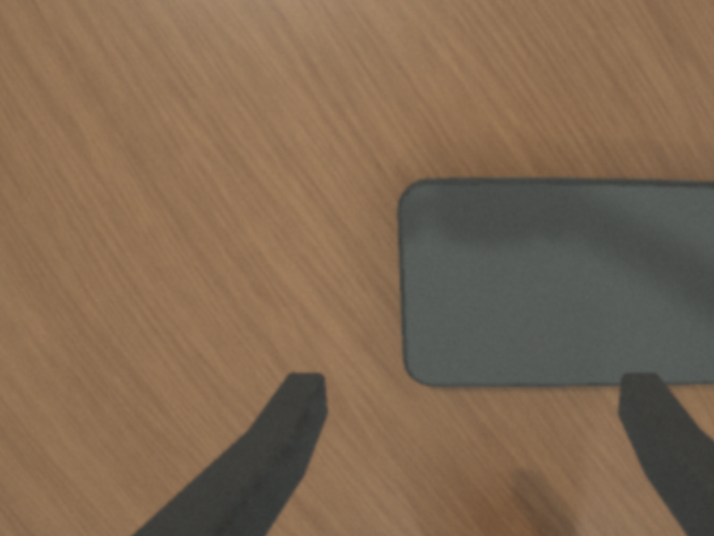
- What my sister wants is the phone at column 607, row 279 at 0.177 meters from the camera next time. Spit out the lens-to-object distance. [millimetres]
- 230 millimetres.
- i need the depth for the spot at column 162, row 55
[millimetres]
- 248 millimetres.
